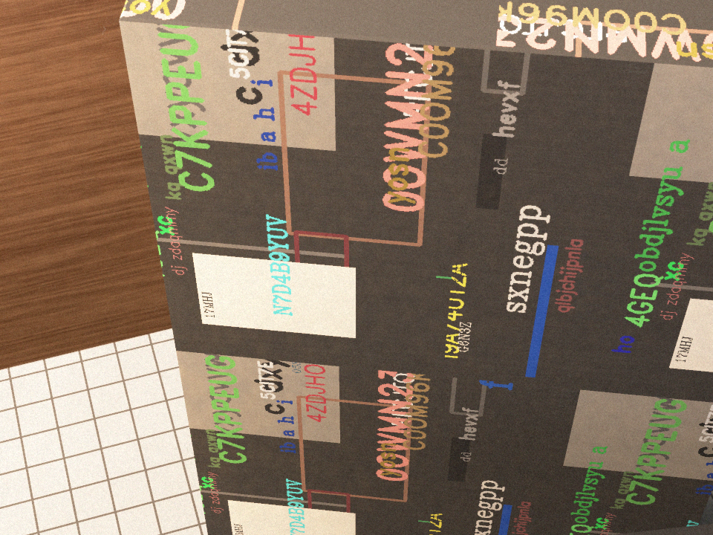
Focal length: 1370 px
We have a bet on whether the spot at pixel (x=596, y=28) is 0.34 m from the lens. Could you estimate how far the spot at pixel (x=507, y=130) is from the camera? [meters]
Around 0.383 m.
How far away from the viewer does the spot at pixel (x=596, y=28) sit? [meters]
Approximately 0.365 m.
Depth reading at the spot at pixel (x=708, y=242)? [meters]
It's roughly 0.409 m from the lens.
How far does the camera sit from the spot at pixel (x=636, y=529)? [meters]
Roughly 0.545 m from the viewpoint.
